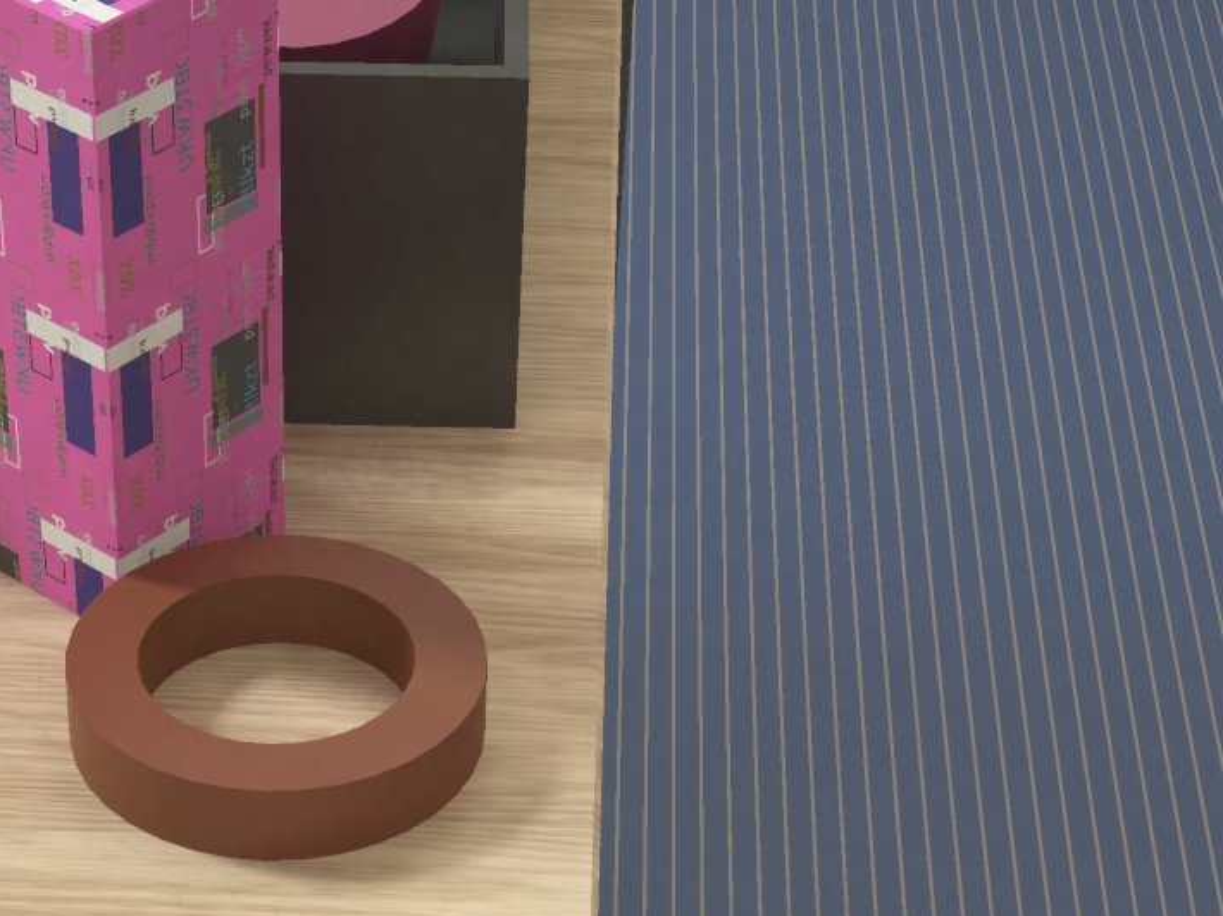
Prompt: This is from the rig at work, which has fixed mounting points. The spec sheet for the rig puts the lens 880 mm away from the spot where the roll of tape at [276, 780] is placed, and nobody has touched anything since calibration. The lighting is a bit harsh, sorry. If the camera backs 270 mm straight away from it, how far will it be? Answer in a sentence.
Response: It works out to 1150 mm.

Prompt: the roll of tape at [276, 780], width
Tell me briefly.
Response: 112 mm

